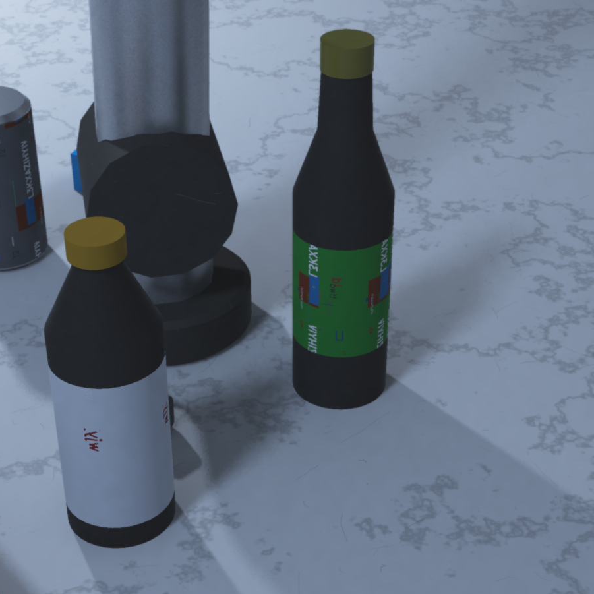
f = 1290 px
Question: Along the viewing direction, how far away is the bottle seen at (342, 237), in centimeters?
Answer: 74 centimetres

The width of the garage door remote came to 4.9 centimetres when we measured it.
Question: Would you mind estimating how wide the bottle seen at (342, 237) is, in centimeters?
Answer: 5.8 centimetres

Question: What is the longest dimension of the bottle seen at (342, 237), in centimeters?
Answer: 23.5 centimetres

